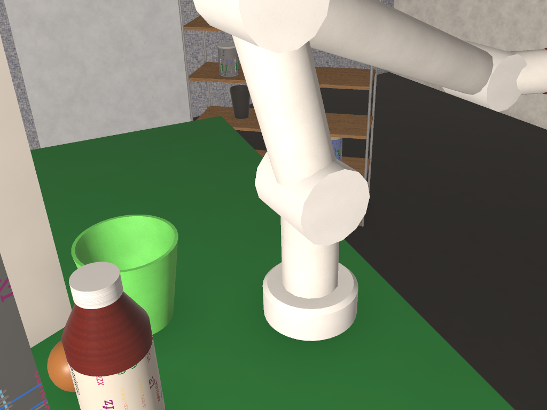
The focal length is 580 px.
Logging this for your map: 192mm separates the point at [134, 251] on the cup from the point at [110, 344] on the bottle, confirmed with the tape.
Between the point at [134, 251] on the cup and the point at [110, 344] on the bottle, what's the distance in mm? Straight line: 192 millimeters.
